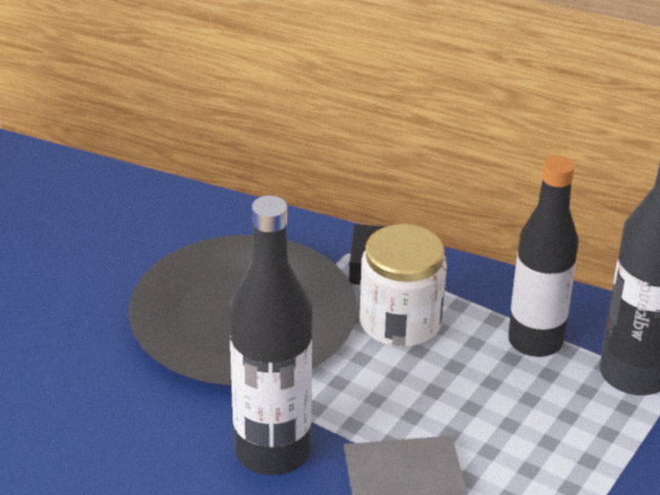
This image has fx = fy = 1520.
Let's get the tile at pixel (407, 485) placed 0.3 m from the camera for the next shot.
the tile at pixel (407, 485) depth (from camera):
1.46 m
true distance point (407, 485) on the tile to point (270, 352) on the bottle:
0.2 m
